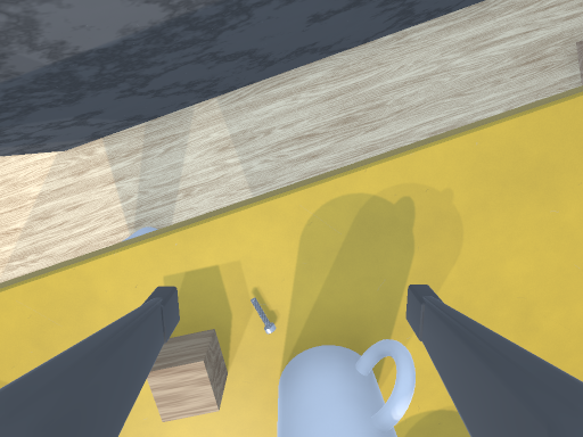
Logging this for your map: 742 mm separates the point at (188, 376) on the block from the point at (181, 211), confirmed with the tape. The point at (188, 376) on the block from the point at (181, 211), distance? 742 mm
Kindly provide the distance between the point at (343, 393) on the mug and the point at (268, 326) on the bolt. Approx. 65 mm
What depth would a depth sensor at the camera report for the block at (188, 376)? Approx. 220 mm
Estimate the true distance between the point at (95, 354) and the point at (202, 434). Approx. 218 mm
